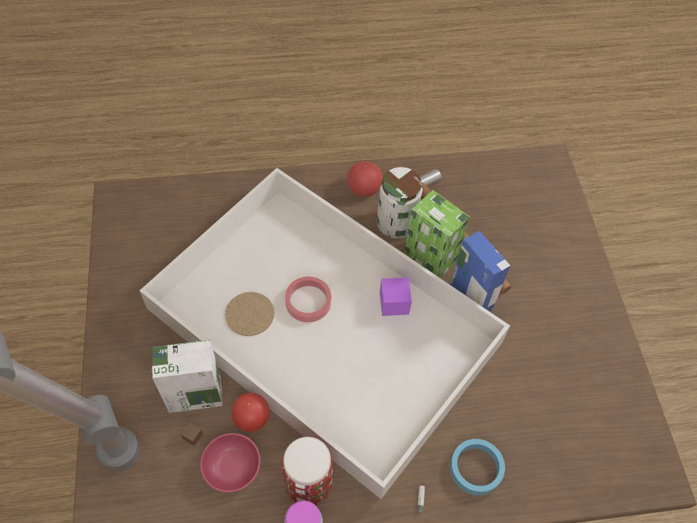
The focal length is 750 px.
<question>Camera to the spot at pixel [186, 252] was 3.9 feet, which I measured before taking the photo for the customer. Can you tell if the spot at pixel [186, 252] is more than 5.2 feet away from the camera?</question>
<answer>no</answer>
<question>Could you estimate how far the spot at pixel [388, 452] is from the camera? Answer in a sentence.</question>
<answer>The depth is 3.6 feet.</answer>
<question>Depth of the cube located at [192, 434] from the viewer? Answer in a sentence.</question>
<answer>That's 3.5 feet.</answer>
